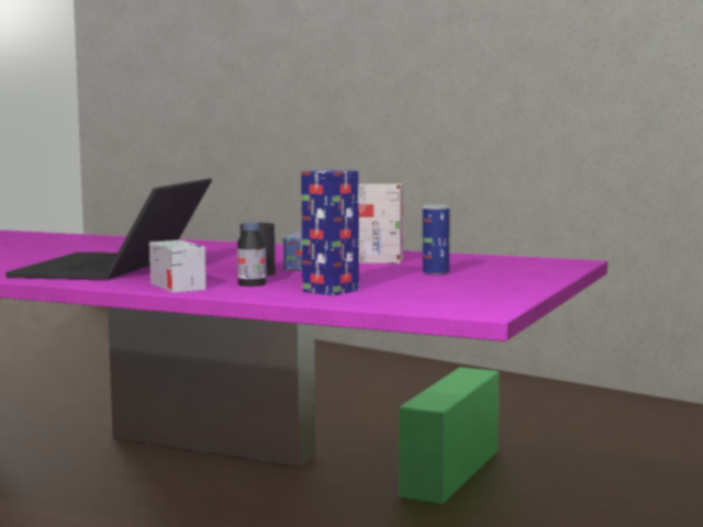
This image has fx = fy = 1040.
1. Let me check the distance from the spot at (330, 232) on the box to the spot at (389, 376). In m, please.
3.3 meters.
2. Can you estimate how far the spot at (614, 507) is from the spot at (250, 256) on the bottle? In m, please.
1.9 meters.
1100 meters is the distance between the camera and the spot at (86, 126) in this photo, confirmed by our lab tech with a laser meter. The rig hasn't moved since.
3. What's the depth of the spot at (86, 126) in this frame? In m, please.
That 1100 meters doesn't fit this picture. I'd estimate 6.9 meters.
